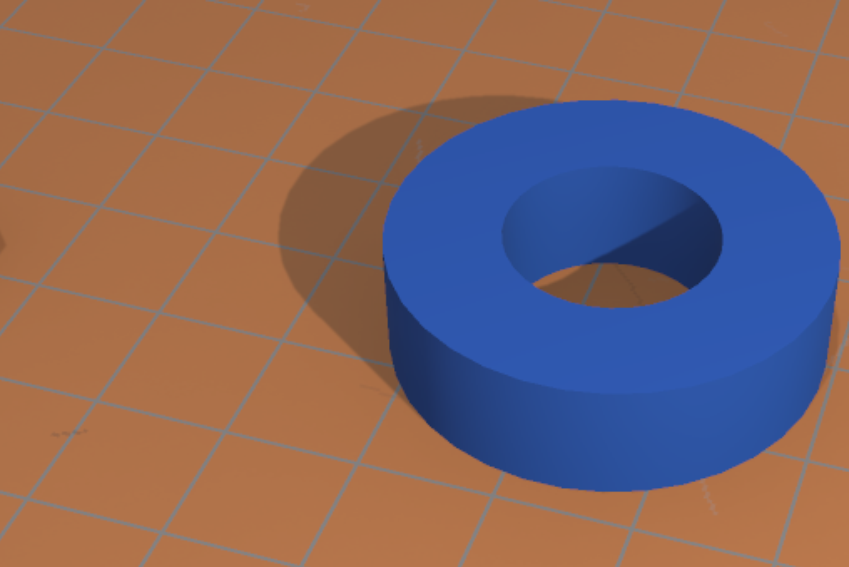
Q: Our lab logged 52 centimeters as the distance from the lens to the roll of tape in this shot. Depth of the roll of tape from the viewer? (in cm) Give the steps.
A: Distance from the camera ≈ 52.0 cm, as given
Answer: 52.0 cm
